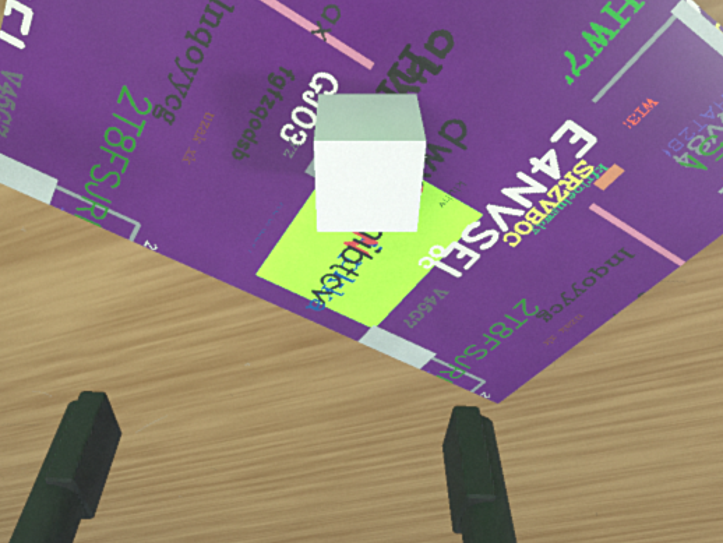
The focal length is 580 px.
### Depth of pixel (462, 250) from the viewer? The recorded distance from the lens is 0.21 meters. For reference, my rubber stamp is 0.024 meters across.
The camera is 0.21 meters from pixel (462, 250).

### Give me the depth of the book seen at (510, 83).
It's 0.171 meters away.

